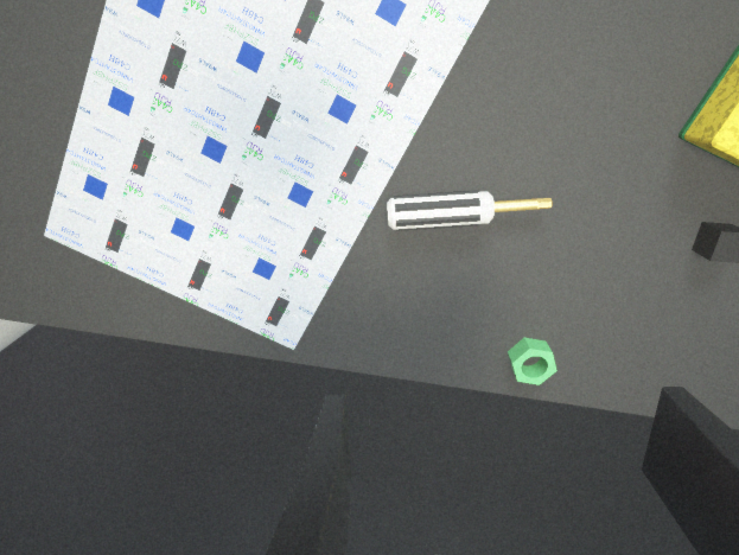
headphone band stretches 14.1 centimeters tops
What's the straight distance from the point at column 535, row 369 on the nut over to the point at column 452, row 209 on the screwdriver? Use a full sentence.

Taking depth into account, the point at column 535, row 369 on the nut and the point at column 452, row 209 on the screwdriver are 16.3 centimeters apart.

